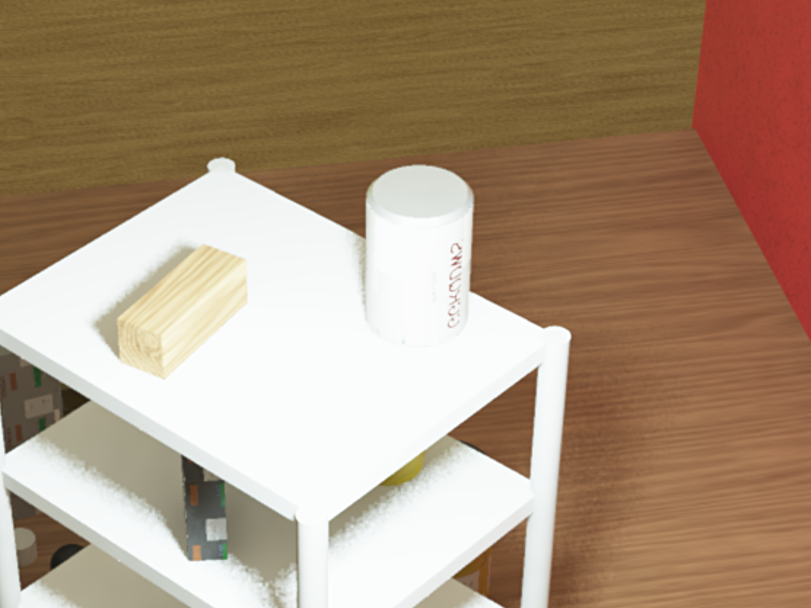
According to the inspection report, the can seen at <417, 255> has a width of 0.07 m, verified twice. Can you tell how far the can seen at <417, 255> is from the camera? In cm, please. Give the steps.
Actual size = 7.0 cm (given)
Endpoints: (367, 255), (470, 257)
Size in pixels = sqrt((470 - 367)**2 + (257 - 255)**2) = 103 px
Focal length ~ 2390 px
Distance = focal length * actual size / size in pixels = 2390 * 7.0 / 103 = 162.4 cm
